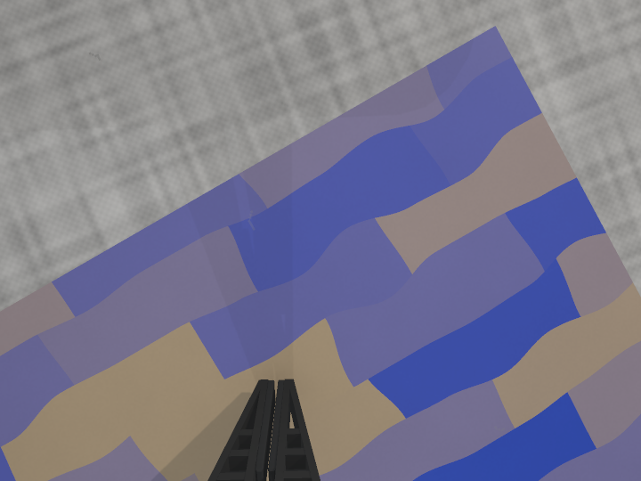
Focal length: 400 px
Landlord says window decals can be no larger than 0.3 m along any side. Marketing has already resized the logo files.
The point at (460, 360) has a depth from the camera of 0.113 m.
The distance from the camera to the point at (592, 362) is 0.115 m.
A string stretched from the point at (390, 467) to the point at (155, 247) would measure 0.088 m.
